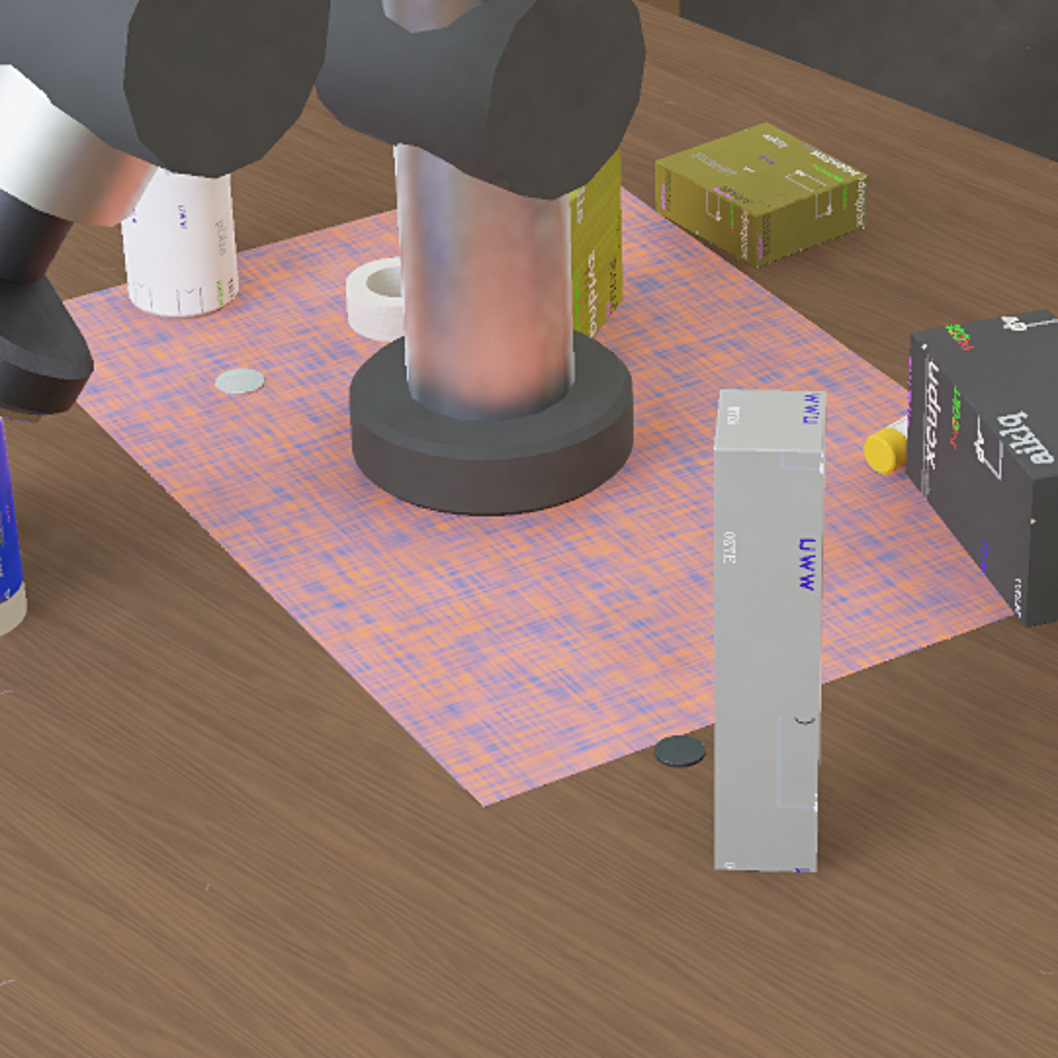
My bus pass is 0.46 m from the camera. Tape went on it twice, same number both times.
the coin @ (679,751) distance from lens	1.43 m.
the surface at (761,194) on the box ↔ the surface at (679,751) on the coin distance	0.44 m.
